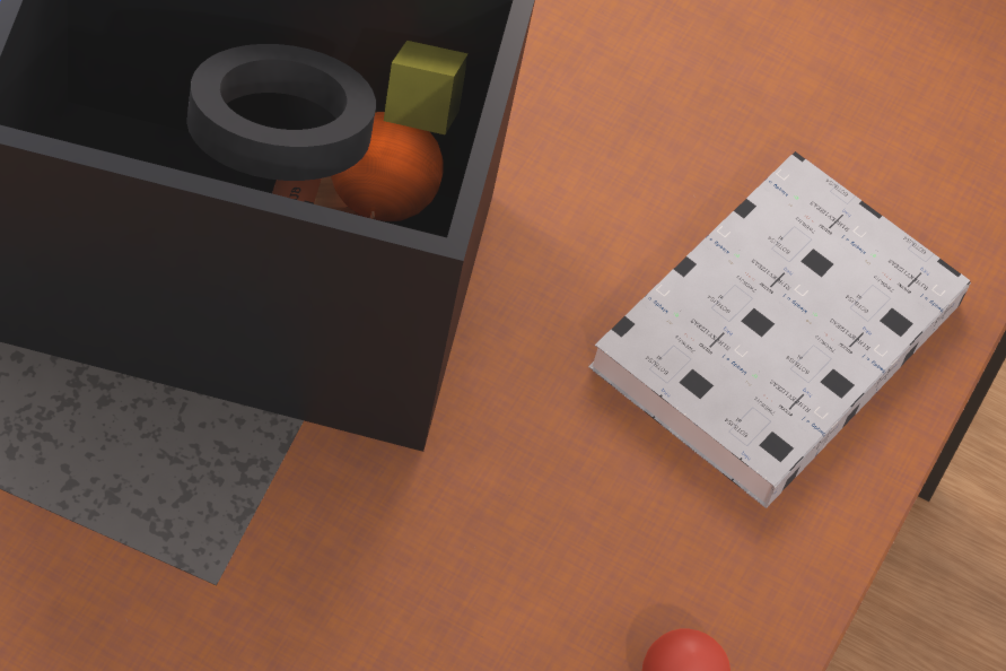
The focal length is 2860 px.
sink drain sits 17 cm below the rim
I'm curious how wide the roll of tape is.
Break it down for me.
Depth ≈ 167.6 cm
Edges: (188, 101), (372, 123)
Size in pixels = √((372 - 188)² + (123 - 101)²) = 185 px
Actual size = depth × size in pixels / focal length = 167.6 × 185 / 2860 = 10.8 cm
